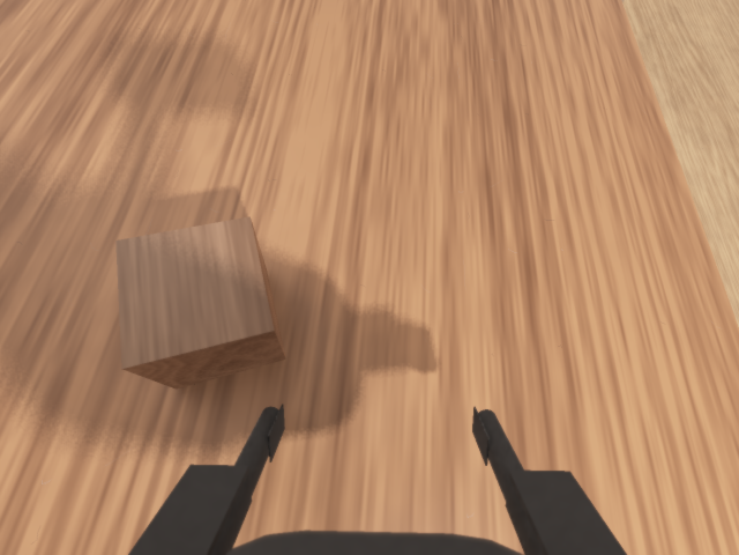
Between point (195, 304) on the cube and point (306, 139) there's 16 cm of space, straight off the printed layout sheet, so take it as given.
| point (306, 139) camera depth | 26 cm |
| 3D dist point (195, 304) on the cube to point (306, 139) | 16 cm |
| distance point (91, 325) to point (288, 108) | 19 cm |
